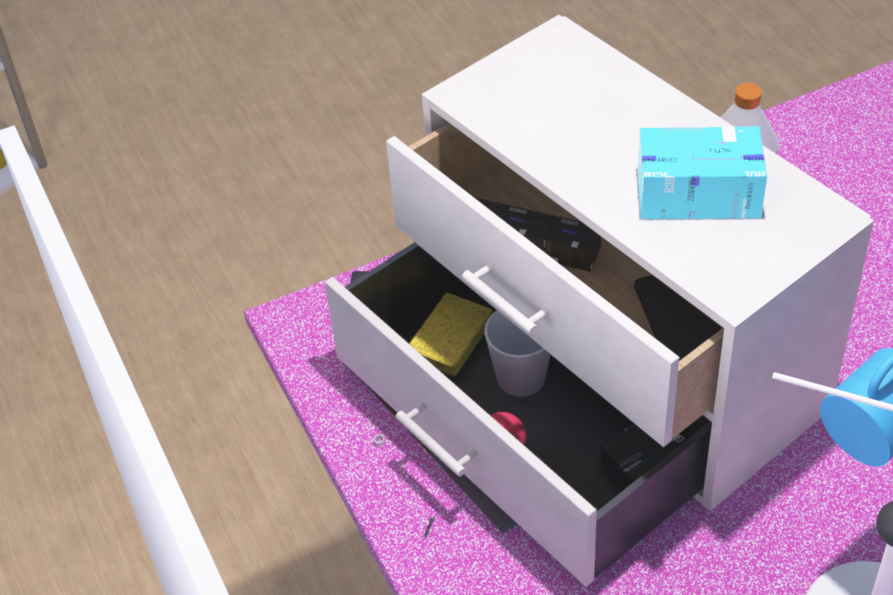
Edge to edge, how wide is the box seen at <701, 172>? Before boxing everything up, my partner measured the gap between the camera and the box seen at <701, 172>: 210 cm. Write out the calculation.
Distance = 210.0 cm (from the question)
Opposite edges: (638, 172), (766, 172)
Span in pixels = 766 − 638 = 128 px
Focal length ≈ 1490 px
Real span = distance × span in pixels / focal length = 210.0 × 128 / 1490 = 18.0 cm
